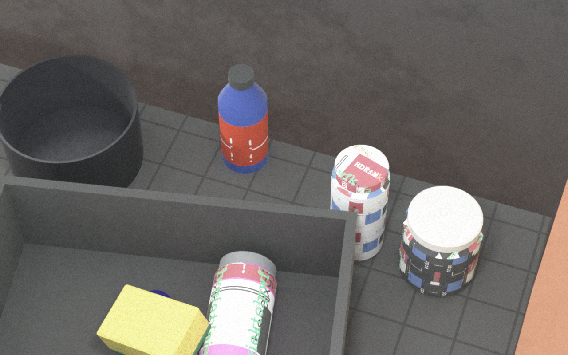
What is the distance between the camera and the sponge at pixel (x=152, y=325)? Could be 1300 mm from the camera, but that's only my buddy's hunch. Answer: 1181 mm.
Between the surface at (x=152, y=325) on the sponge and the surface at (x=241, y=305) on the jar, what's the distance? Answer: 97 mm.
